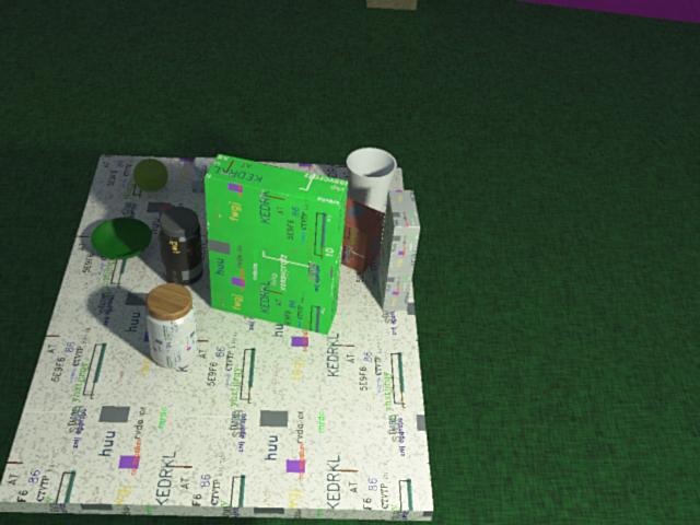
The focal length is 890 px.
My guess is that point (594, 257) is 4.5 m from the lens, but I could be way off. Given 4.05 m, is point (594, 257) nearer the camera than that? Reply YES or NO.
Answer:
YES.
